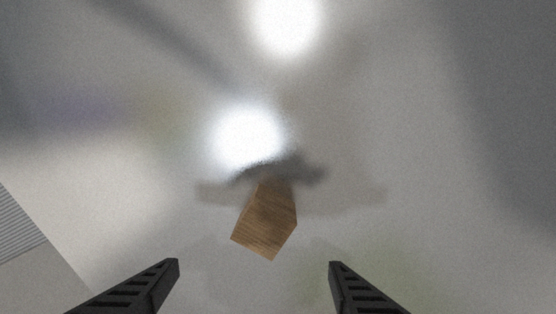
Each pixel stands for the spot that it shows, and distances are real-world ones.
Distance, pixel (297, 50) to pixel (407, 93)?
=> Straight line: 95 millimetres.
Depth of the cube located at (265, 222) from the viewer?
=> 159 millimetres from the camera.
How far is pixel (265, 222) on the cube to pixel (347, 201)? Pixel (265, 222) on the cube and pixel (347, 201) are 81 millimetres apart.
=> It's 81 millimetres.
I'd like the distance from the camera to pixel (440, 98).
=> The depth is 169 millimetres.
